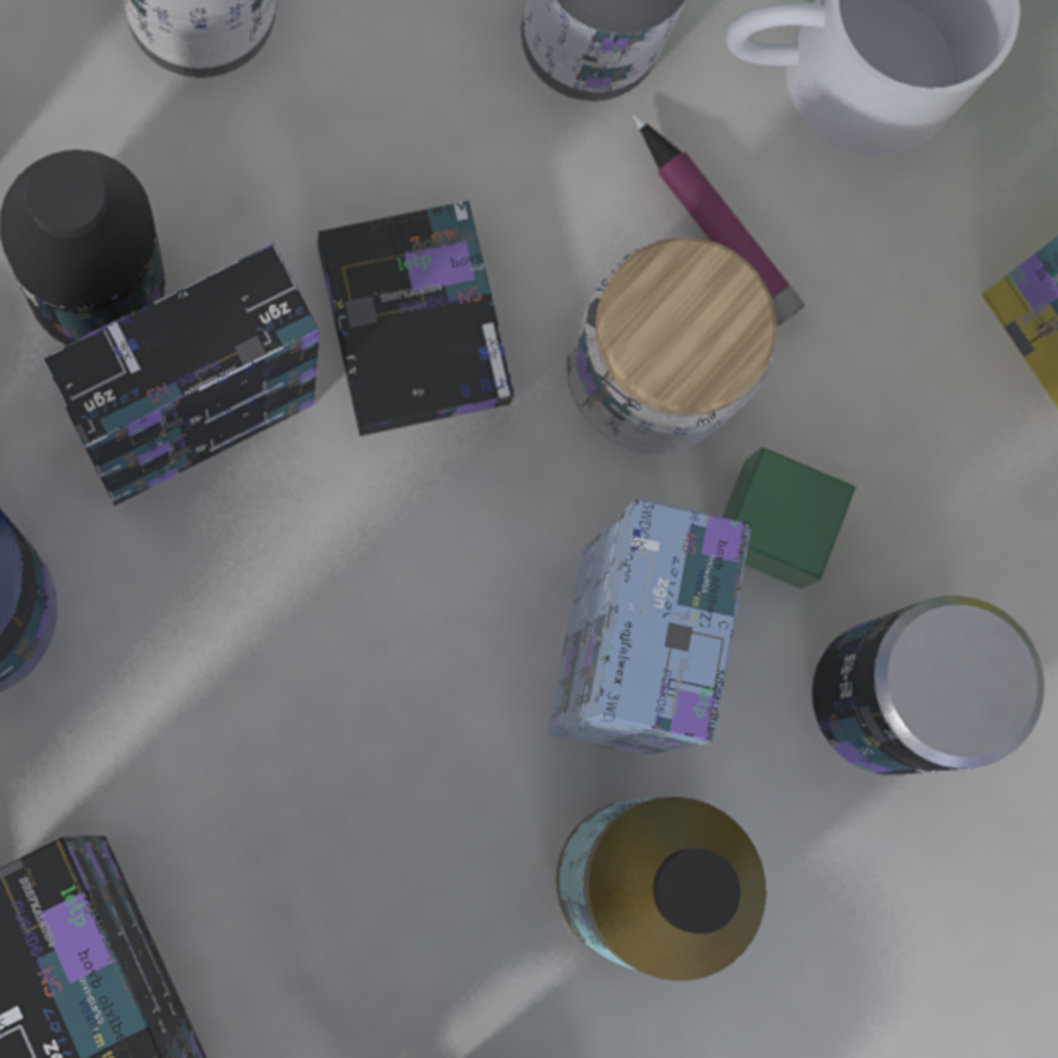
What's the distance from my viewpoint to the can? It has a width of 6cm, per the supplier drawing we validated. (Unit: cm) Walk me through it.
True span ≈ 6.0 cm (given)
Edge pixels: (920, 603), (935, 771)
Span in pixels = √((935 − 920)² + (771 − 603)²) = 169 px
Focal length ≈ 2410 px
Depth = focal length × true span / span in pixels = 2410 × 6.0 / 169 = 85.6 cm
